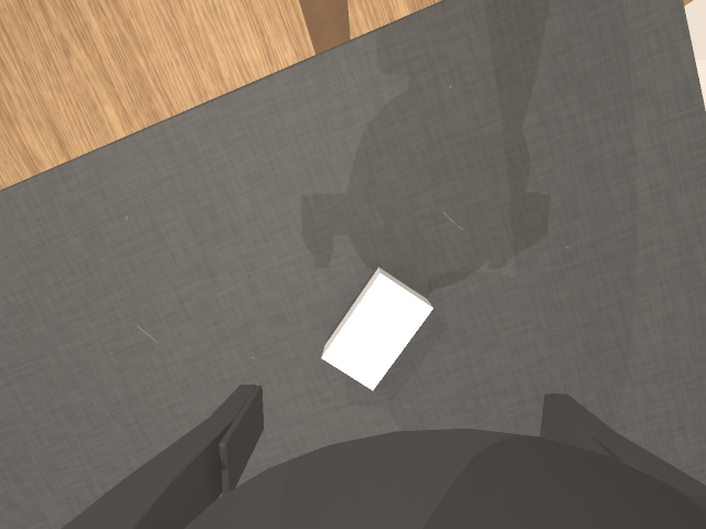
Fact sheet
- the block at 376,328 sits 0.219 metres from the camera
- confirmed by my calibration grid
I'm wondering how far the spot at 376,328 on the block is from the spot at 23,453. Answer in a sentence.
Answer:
A straight line from the spot at 376,328 on the block to the spot at 23,453 would be 0.304 metres long.
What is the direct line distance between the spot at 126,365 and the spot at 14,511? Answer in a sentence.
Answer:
From the spot at 126,365 to the spot at 14,511 it is 0.171 metres.
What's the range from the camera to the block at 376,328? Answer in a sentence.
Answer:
The block at 376,328 has a depth from the camera of 0.219 metres.
